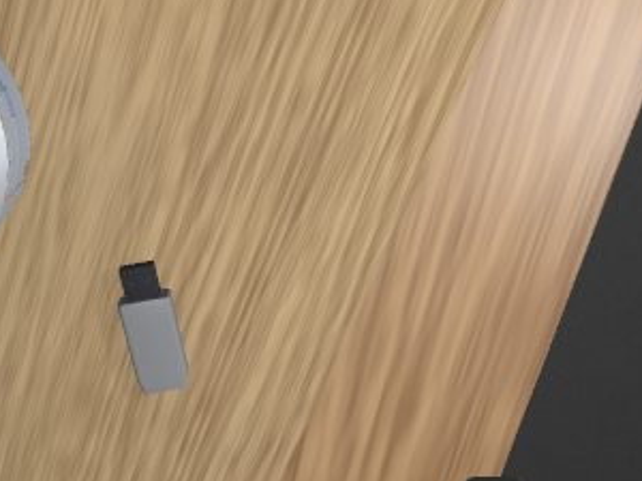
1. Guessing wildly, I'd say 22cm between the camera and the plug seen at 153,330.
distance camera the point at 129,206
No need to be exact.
Maybe 22cm.
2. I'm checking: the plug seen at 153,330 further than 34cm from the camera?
no
